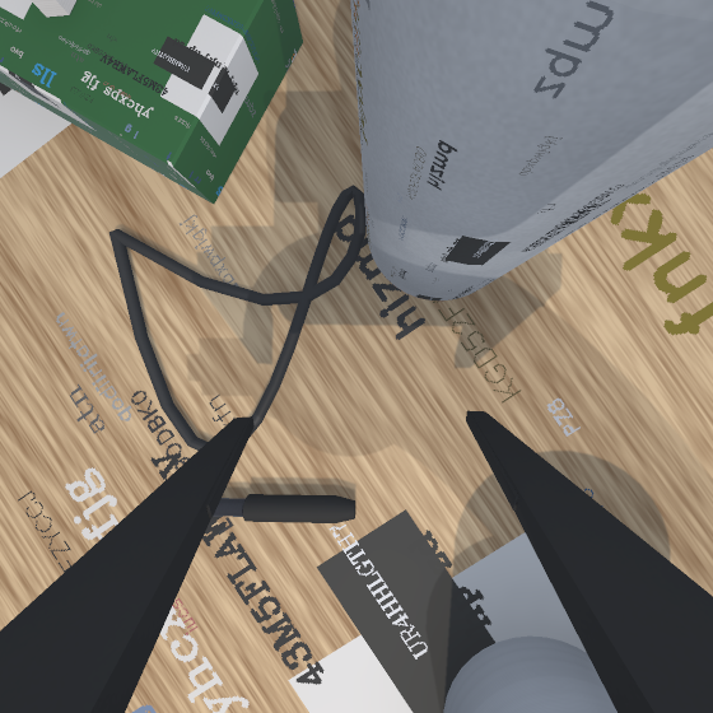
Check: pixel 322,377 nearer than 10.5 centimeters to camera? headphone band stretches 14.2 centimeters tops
nope
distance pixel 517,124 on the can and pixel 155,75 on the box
12.3 centimeters
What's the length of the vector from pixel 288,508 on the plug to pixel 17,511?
11.6 centimeters
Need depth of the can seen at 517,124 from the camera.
3 centimeters
